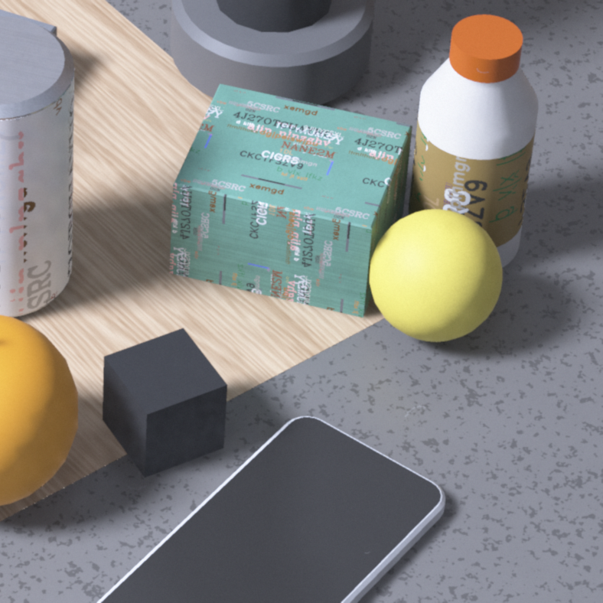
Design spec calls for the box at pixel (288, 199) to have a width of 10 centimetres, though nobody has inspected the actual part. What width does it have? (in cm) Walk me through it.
Depth ≈ 143.5 cm
Opposite edges: (178, 173), (394, 223)
Apparent span = sqrt((394 - 178)^2 + (223 - 173)^2) = 222 px
Focal length ≈ 3300 px
True span = depth * apparent span / focal length = 143.5 * 222 / 3300 = 9.7 cm
